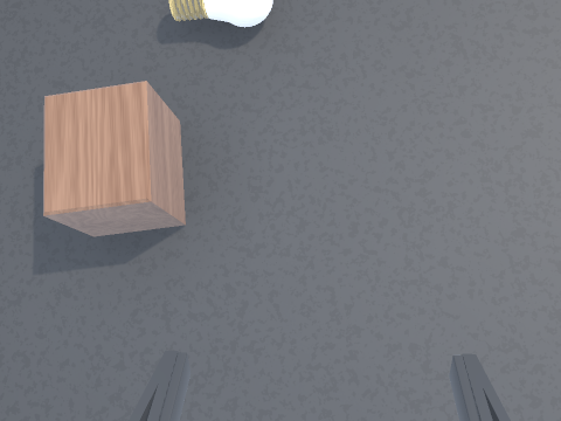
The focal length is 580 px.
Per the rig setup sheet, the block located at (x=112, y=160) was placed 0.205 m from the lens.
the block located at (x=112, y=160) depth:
0.205 m
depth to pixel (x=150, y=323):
0.231 m
